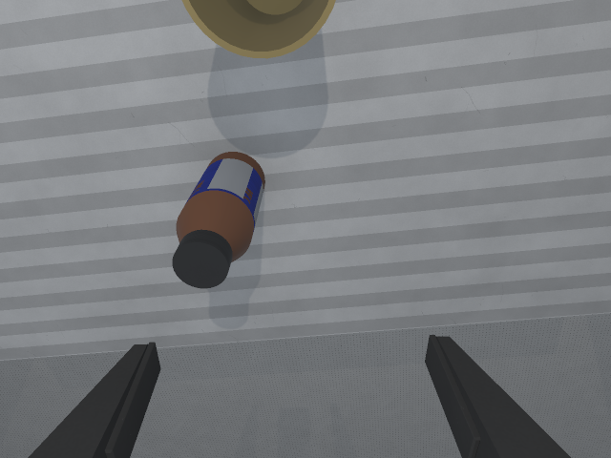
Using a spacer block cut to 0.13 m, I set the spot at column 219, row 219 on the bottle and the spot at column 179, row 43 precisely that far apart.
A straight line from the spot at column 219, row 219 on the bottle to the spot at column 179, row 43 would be 0.13 m long.
